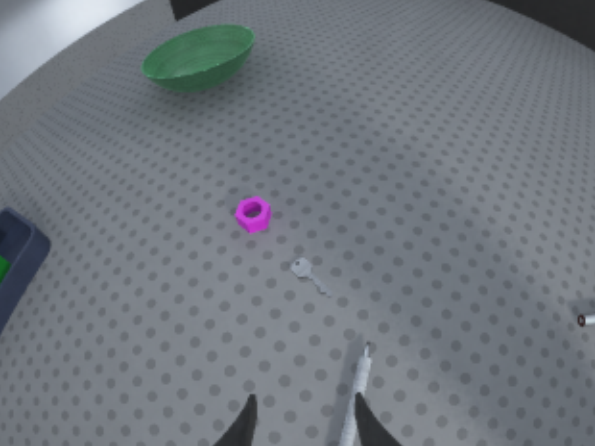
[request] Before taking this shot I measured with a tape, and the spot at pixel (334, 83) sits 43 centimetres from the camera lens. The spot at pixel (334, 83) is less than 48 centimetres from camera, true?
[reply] Yes.
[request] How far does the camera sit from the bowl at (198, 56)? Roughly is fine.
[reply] 49 centimetres from the camera.
